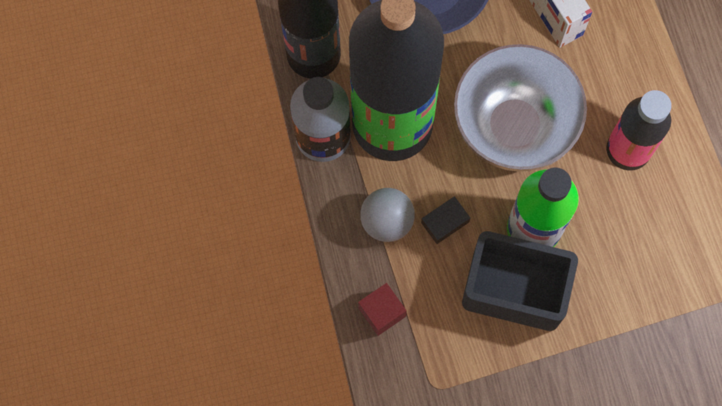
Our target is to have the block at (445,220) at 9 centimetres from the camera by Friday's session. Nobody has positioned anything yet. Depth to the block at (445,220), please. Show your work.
True size ≈ 4.5 cm
Endpoints: (428, 232), (463, 208)
Apparent size = sqrt((463 - 428)^2 + (232 - 208)^2) = 42 px
Focal length ≈ 1350 px
Depth = focal length * true size / apparent size = 1350 * 4.5 / 42 = 144.6 cm
